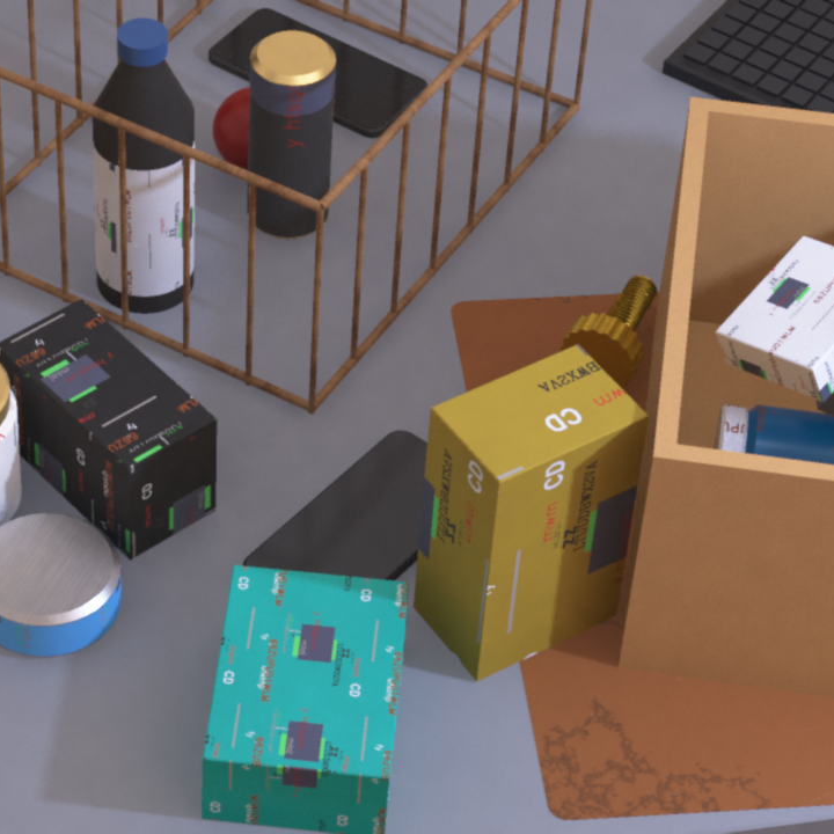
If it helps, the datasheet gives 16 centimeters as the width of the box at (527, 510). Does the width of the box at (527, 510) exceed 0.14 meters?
Yes
